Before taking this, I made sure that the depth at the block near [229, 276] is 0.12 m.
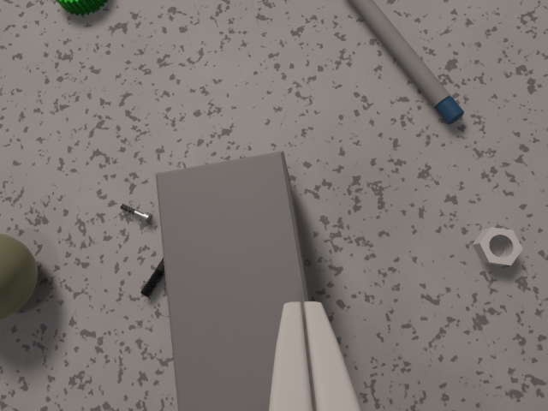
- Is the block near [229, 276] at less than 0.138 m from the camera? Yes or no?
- yes
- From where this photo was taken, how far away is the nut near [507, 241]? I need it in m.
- 0.147 m
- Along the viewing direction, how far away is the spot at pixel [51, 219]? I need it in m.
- 0.17 m
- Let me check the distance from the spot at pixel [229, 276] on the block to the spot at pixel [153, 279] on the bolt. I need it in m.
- 0.051 m
